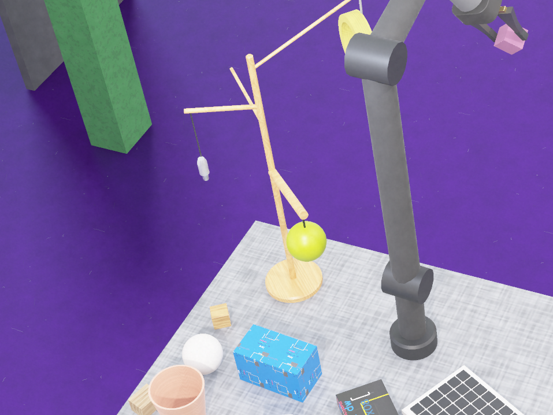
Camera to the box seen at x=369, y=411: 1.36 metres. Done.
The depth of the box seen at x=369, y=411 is 1.36 metres.
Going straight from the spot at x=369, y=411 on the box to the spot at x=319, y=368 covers 0.09 metres.
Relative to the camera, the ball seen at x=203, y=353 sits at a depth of 1.43 metres.
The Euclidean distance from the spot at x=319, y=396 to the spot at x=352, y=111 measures 1.3 metres.
